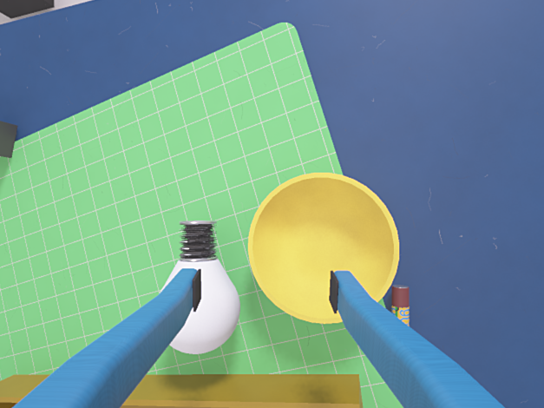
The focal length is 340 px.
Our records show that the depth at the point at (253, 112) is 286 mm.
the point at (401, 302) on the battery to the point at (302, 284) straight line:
72 mm
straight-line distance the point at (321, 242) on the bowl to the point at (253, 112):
123 mm
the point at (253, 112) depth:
286 mm
